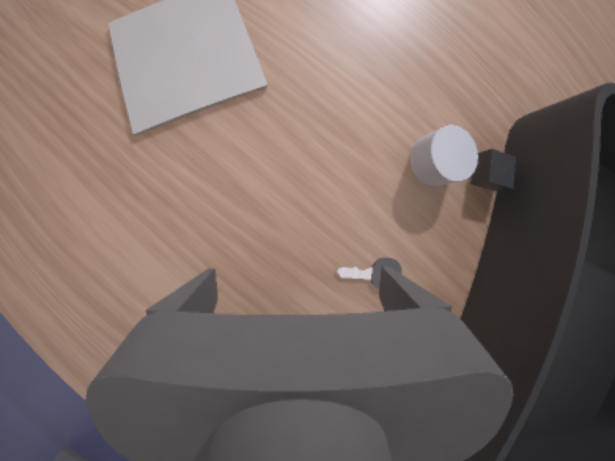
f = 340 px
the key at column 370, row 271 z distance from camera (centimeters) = 21
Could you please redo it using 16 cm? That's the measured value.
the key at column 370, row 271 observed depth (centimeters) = 16
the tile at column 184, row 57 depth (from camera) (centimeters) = 14
